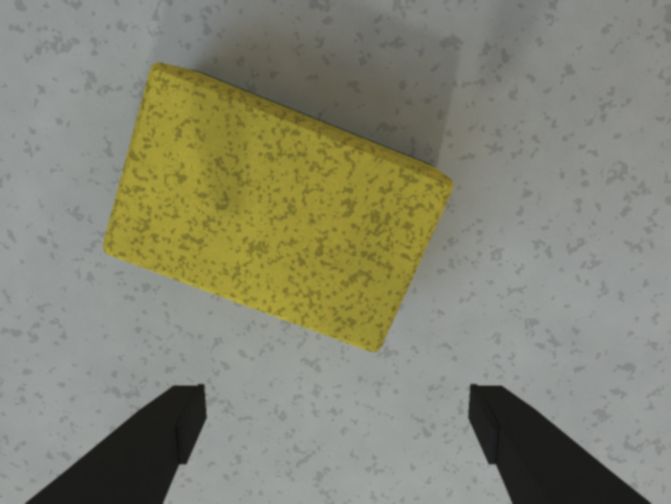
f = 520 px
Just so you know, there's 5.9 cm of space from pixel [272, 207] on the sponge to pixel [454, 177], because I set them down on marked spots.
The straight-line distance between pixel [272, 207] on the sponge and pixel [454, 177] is 5.9 cm.
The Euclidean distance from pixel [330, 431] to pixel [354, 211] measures 8.9 cm.
